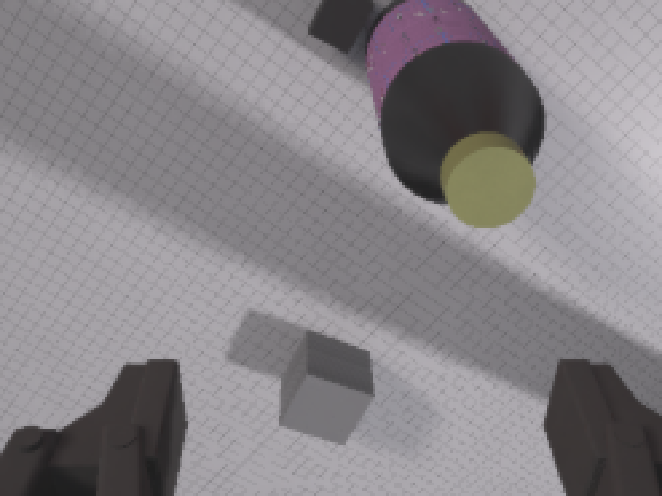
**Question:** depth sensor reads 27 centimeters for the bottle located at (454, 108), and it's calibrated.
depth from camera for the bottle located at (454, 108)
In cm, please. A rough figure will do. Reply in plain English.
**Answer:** It's 27 centimeters away.

